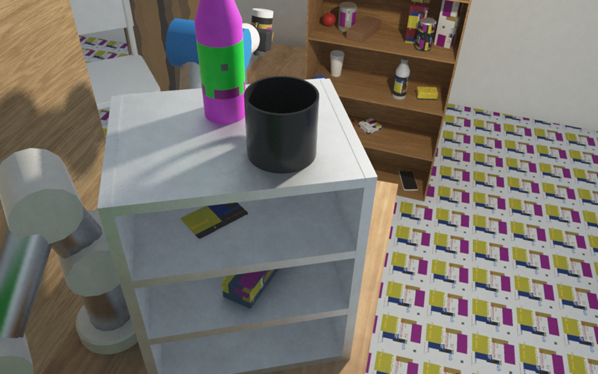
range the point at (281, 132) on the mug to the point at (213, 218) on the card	23 cm
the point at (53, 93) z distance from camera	122 cm
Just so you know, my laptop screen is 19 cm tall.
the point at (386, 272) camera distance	226 cm
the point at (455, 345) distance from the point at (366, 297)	114 cm
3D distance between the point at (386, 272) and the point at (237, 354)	143 cm
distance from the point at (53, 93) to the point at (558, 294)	200 cm
